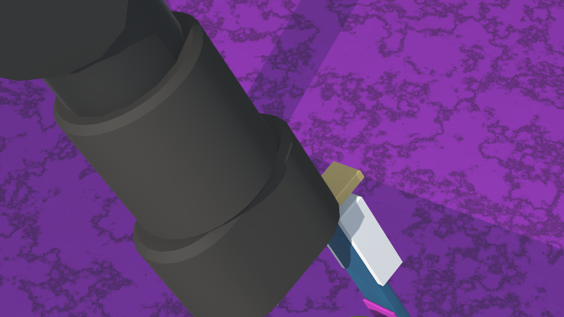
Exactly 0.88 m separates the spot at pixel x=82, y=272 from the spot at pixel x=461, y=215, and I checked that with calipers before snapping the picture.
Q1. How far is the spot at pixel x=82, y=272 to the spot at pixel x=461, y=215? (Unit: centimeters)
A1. 88 centimetres

